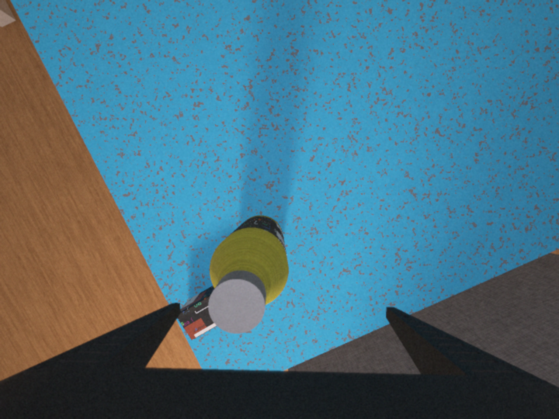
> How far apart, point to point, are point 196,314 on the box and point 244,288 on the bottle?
183 mm
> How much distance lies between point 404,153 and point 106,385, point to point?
331 mm
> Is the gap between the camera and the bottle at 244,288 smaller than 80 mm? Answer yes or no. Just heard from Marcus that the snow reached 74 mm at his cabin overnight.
no
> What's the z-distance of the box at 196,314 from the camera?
254 mm
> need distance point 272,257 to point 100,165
277 mm
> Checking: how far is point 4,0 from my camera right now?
1003 mm
